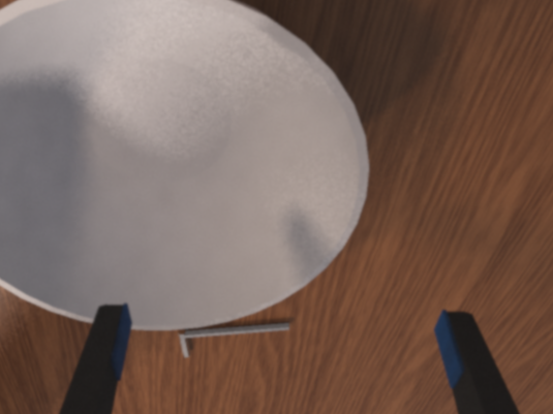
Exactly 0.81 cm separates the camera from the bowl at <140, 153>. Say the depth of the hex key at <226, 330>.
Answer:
29.8 cm
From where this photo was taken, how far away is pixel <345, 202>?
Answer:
18.5 cm
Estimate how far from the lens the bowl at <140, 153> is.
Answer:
0.81 cm can't be right. It looks like about 21 cm.
